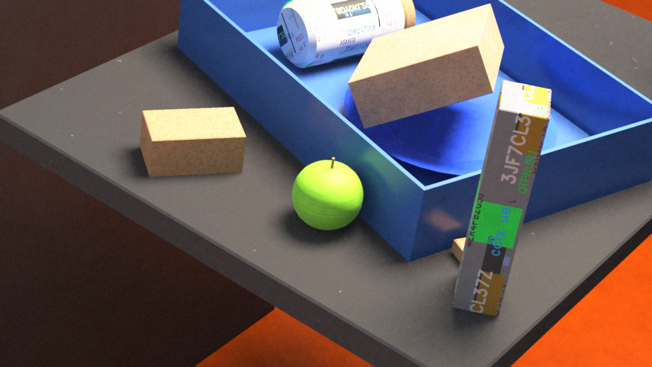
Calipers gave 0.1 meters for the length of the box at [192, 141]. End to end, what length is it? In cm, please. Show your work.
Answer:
True span ≈ 10.0 cm (your figure)
Answer: 10.0 cm
